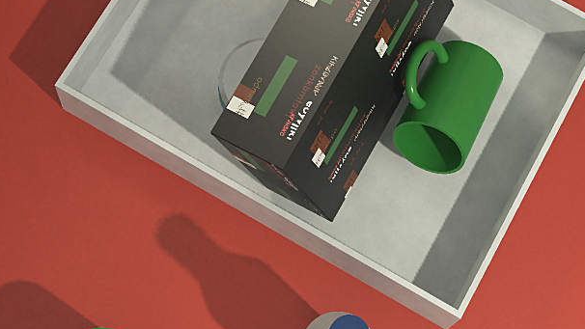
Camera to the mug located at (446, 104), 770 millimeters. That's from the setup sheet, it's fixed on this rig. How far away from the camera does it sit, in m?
0.77 meters
